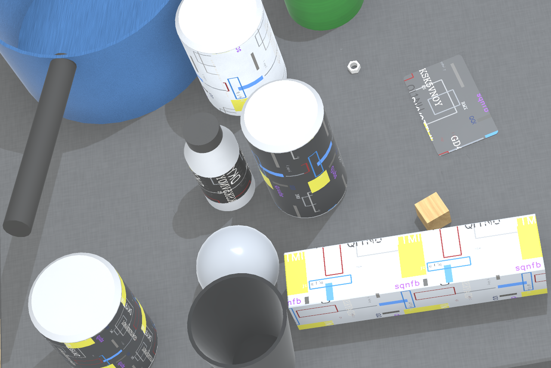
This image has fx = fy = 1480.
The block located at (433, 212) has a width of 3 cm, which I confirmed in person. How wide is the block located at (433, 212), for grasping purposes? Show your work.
True size = 3.0 cm (from the question)
There's nothing to calculate: the width is 3.0 cm.
